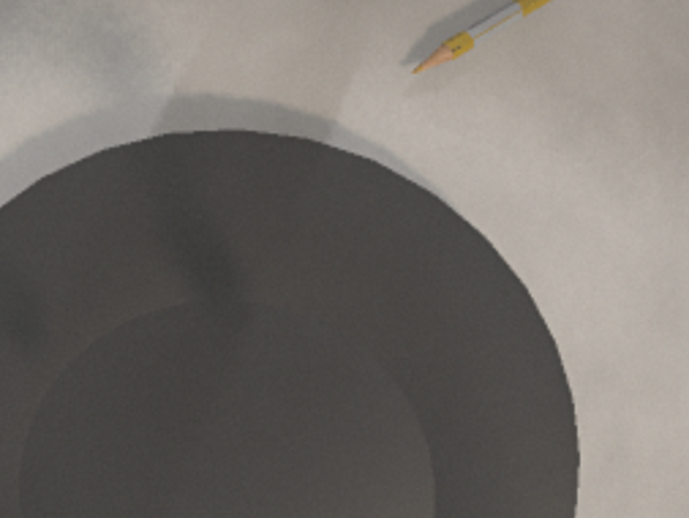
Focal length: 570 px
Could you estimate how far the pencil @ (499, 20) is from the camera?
8.3in
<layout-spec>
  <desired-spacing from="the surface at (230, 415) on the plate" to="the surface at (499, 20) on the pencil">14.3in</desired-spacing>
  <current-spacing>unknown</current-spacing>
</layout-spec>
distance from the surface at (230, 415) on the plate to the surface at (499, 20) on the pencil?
7.1in
